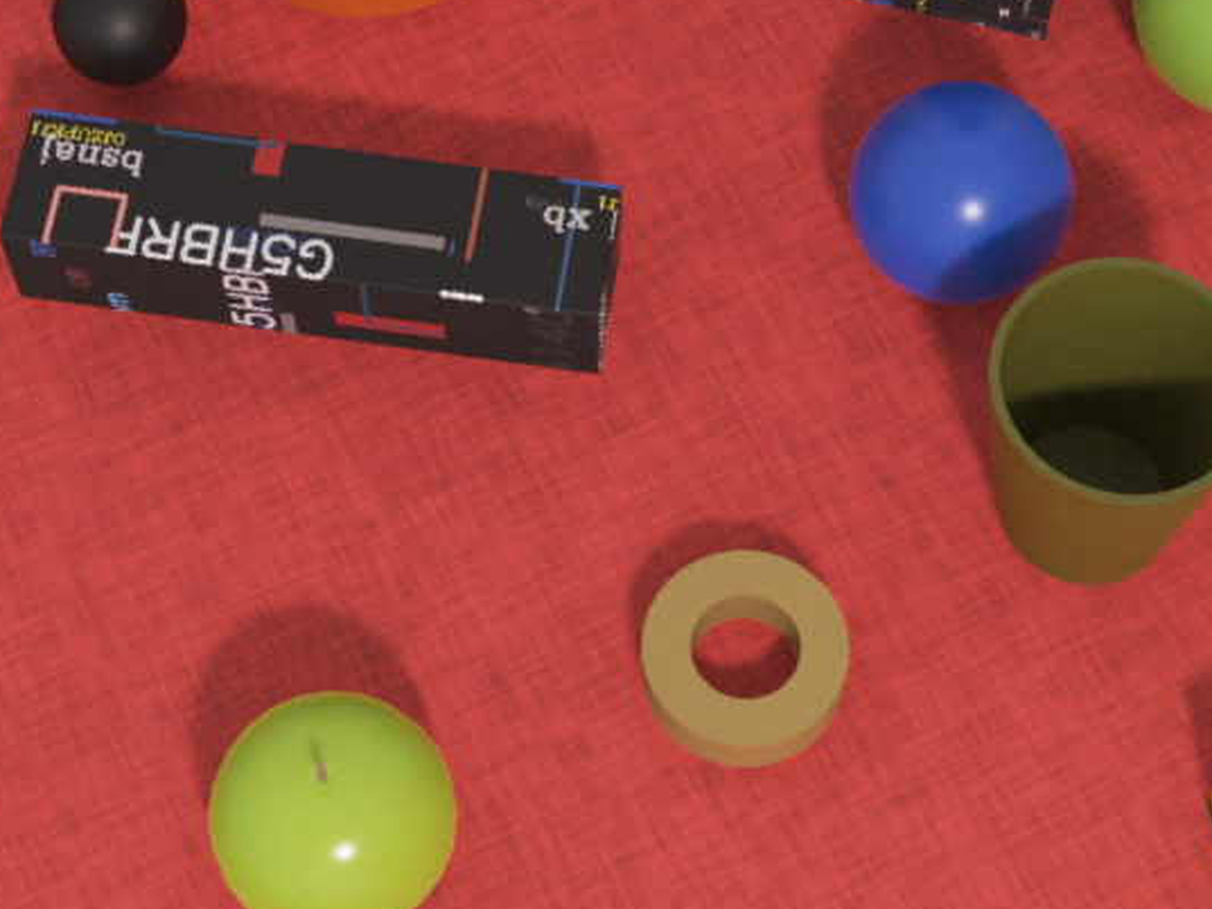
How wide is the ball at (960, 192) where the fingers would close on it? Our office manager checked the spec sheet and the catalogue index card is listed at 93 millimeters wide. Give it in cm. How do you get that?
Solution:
Depth ≈ 93.6 cm
Edges: (849, 192), (1073, 192)
Size in the image = 1073 - 849 = 224 px
Focal length ≈ 3140 px
True size = depth · size in the image / focal length = 93.6 · 224 / 3140 = 6.7 cm
